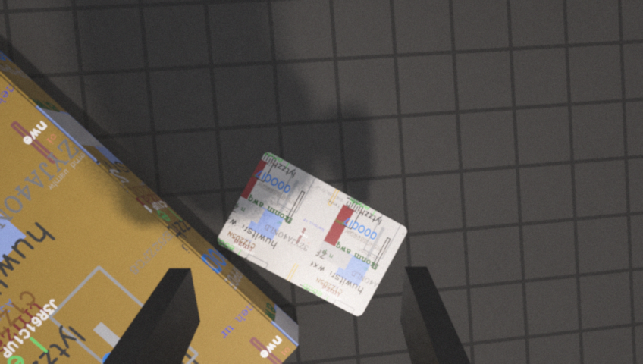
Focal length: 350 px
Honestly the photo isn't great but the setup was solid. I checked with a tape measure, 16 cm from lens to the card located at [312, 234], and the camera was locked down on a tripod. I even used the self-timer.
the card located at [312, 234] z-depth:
16 cm
